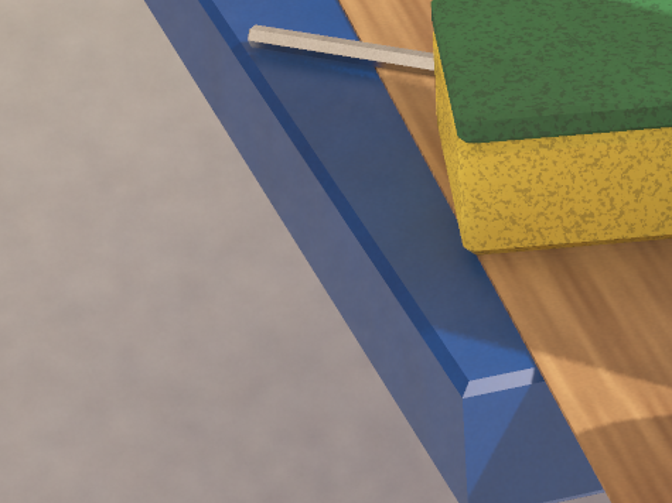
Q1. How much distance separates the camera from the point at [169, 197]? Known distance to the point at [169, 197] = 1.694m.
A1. 1.694m

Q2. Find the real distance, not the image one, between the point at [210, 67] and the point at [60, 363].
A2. 0.943m

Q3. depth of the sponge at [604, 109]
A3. 0.501m

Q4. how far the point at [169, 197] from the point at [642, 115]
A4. 1.2m

